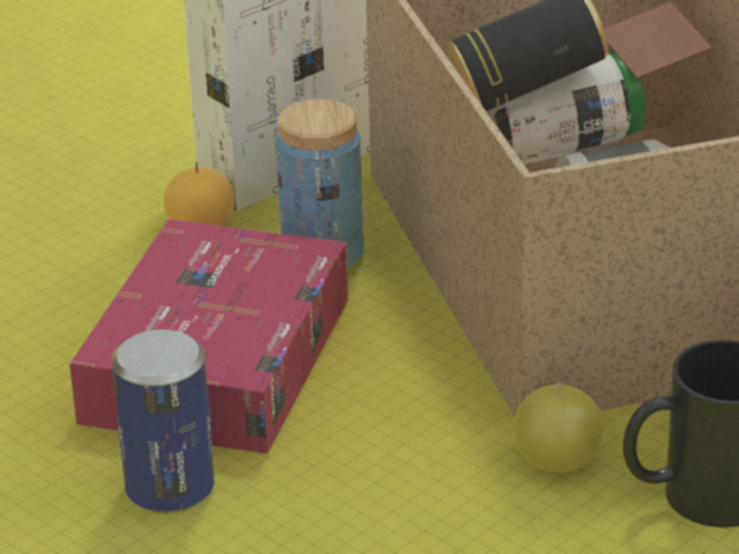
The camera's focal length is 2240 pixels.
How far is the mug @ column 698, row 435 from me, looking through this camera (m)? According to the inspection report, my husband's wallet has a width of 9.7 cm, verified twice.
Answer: 1.57
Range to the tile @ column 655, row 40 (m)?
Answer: 1.93
